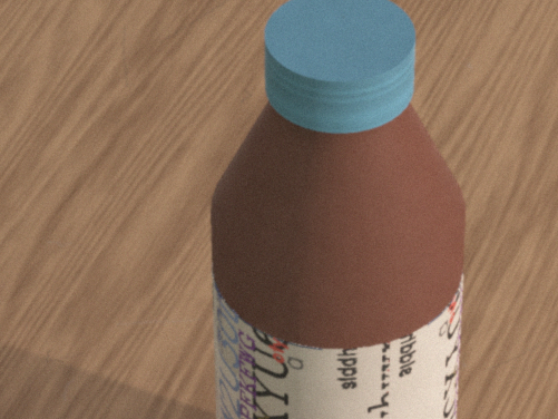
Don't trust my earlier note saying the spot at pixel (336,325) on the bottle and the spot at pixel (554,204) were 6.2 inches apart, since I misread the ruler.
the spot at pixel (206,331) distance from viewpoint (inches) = 27.4
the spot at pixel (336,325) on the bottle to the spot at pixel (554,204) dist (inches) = 7.3
